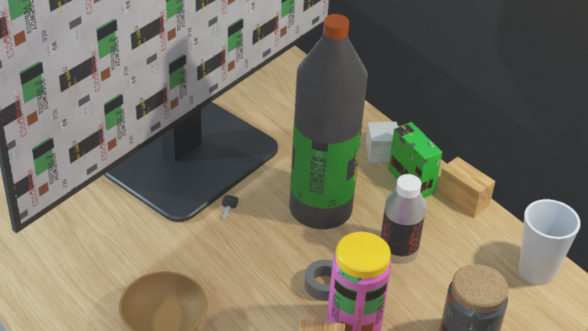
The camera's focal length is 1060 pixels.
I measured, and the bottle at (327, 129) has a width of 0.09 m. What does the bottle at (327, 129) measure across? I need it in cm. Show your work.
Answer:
Physical size = 9.0 cm (from the question)
Answer: 9.0 cm
